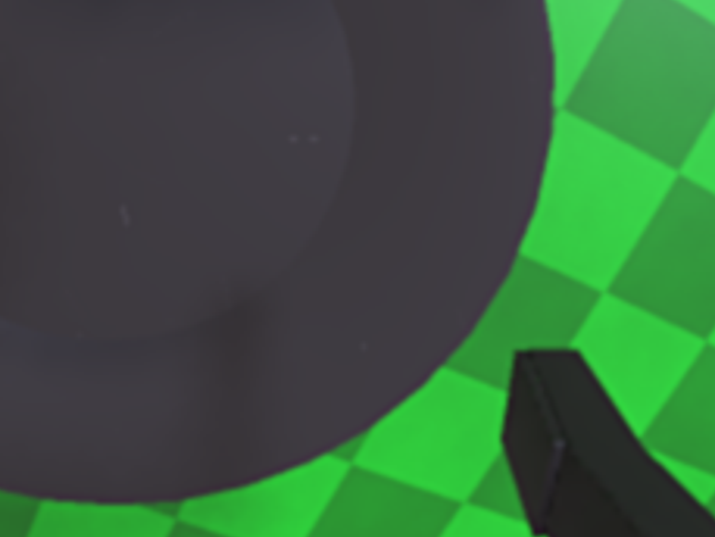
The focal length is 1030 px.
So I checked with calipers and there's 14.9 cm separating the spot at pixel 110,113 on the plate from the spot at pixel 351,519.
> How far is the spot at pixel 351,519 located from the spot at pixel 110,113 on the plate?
14.9 cm
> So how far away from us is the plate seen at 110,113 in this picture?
25 cm
